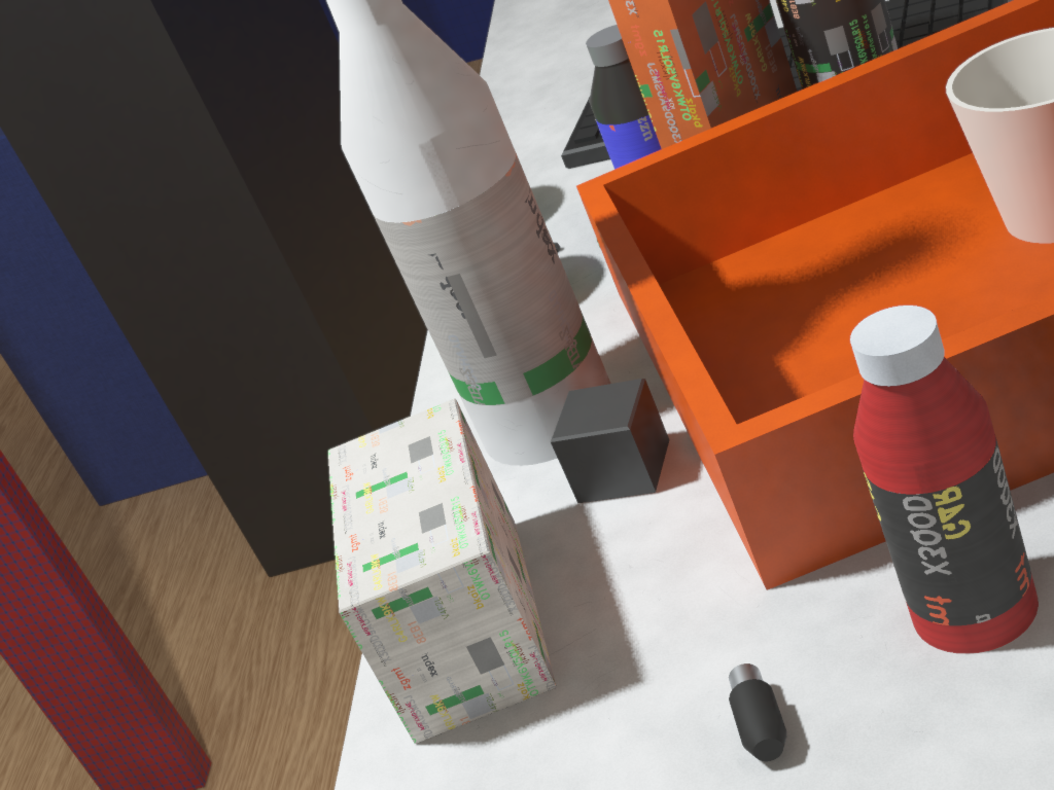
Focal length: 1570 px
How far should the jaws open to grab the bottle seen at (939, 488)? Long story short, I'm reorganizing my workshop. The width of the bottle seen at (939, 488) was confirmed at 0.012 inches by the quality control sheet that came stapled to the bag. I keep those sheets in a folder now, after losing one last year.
I think there's been a mix-up: it looks like 1.9 inches, not 0.012 inches.
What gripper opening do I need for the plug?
0.7 inches
